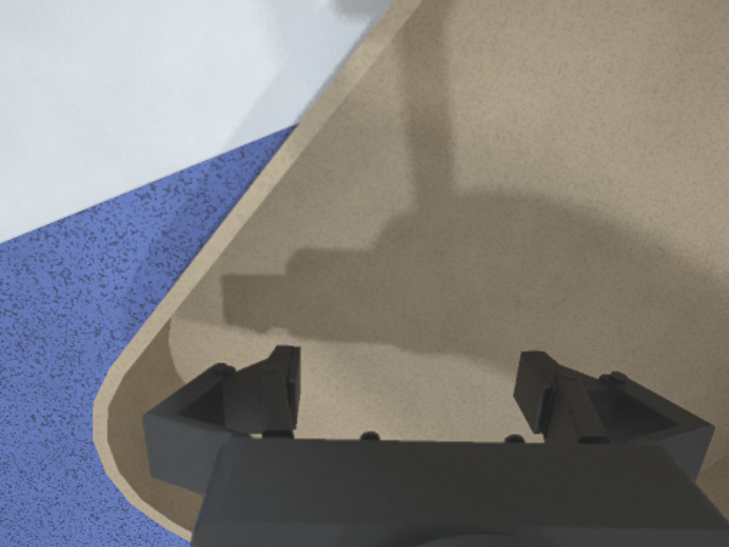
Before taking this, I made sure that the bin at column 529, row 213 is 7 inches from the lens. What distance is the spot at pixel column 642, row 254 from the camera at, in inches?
7.3 inches

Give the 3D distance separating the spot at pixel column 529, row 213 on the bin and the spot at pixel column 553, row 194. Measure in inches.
0.4 inches

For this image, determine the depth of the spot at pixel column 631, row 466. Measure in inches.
4.2 inches

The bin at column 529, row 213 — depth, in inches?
7 inches

